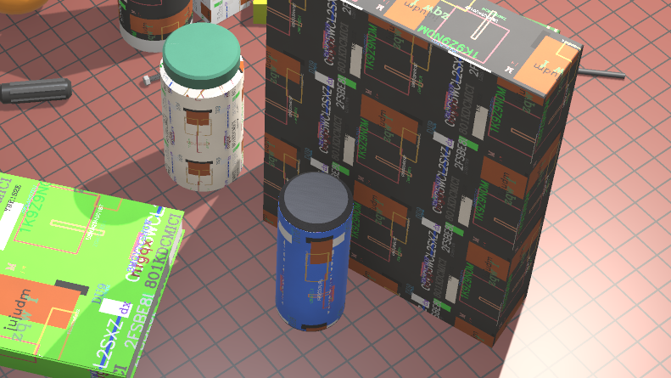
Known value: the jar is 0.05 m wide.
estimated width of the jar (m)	0.05
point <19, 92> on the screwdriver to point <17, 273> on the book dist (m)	0.15
